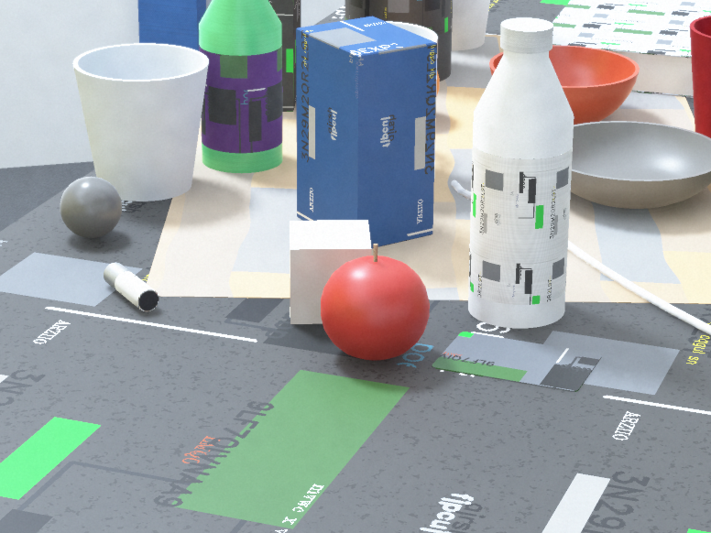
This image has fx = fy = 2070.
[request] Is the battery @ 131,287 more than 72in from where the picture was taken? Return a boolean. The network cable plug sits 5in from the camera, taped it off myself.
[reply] false
